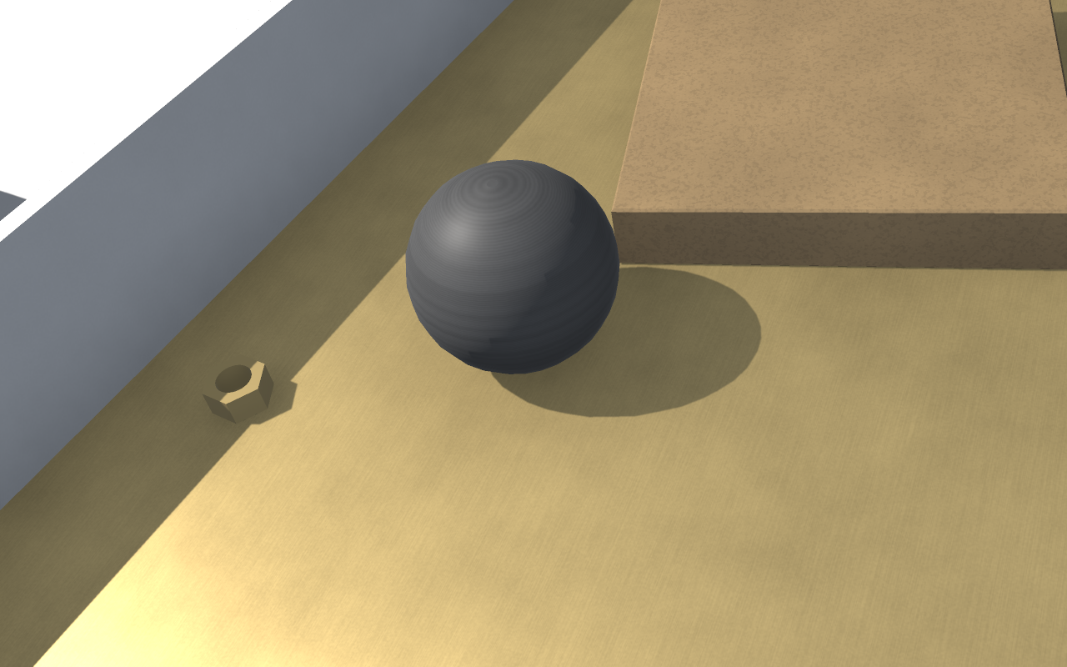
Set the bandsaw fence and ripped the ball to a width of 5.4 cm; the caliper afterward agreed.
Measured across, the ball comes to 5.4 cm.
